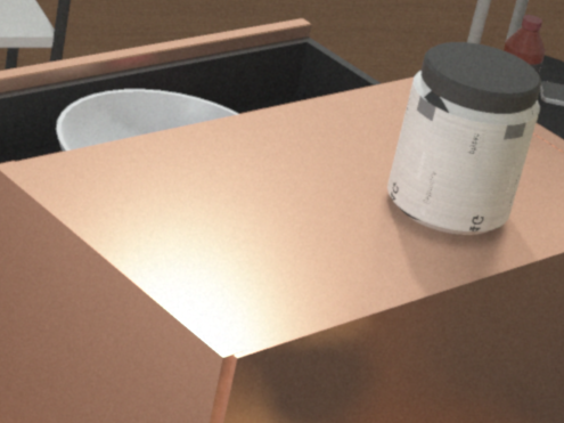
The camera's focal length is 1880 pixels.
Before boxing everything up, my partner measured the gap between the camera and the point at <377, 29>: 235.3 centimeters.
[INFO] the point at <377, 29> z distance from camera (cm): 235.3
